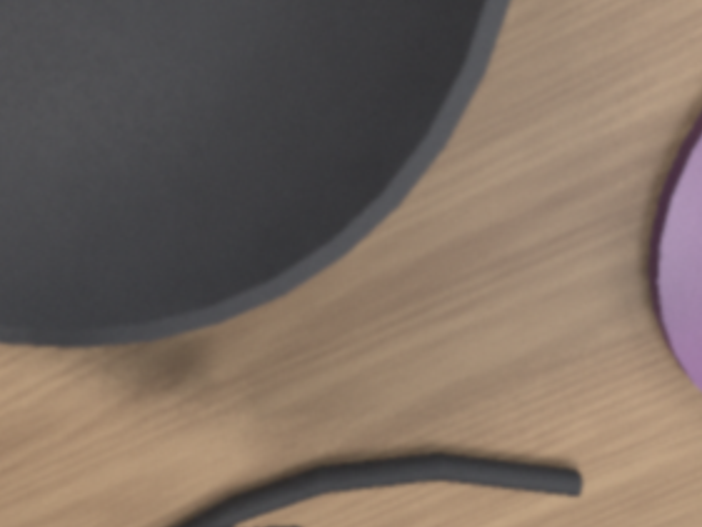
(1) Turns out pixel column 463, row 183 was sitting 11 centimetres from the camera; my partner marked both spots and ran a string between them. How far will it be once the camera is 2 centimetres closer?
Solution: 9 centimetres
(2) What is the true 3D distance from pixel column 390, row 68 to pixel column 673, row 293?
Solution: 6.7 centimetres
